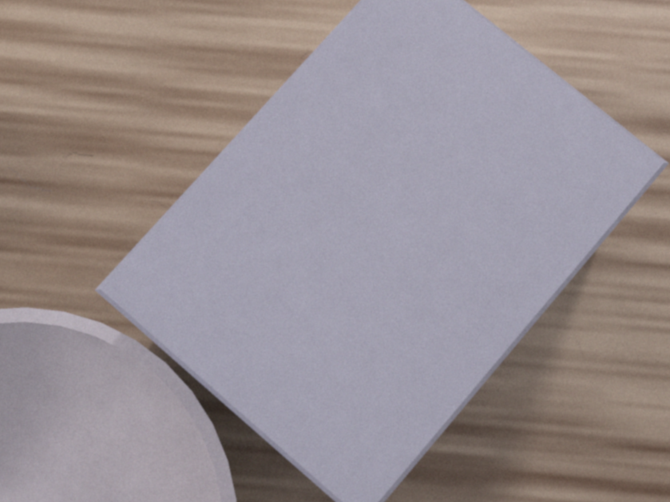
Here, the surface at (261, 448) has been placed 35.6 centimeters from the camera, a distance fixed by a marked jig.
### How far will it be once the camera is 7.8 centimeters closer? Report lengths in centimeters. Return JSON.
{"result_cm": 27.8}

